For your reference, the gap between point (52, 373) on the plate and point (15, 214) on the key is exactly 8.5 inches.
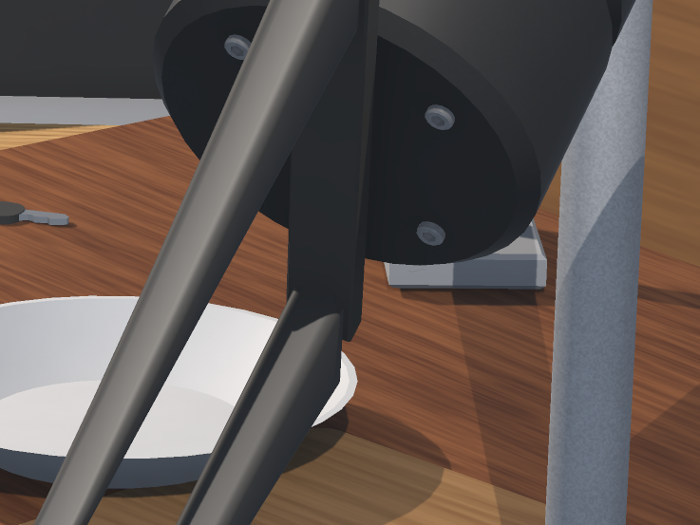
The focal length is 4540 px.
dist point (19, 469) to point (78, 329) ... 4.9 inches.
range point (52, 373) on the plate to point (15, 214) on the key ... 8.5 inches.
